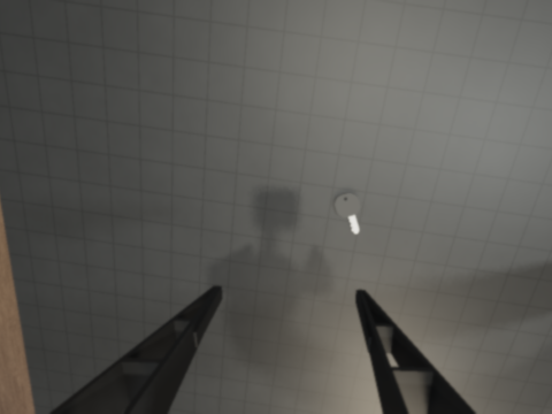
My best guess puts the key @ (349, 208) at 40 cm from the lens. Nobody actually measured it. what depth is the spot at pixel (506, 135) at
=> 27.9 cm
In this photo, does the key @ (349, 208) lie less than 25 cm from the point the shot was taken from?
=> no
